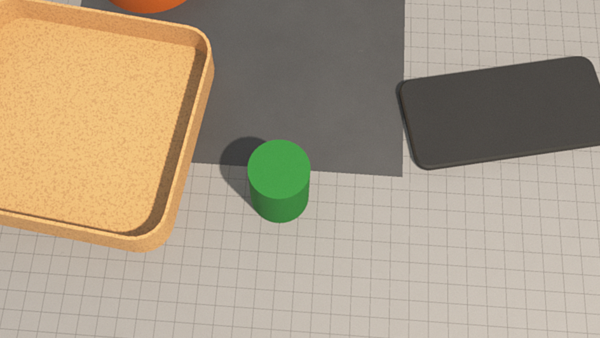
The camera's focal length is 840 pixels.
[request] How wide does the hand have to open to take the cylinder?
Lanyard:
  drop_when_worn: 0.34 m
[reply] 0.041 m.
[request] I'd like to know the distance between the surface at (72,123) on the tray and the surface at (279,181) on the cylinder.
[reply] 0.181 m.
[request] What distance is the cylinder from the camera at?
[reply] 0.567 m.
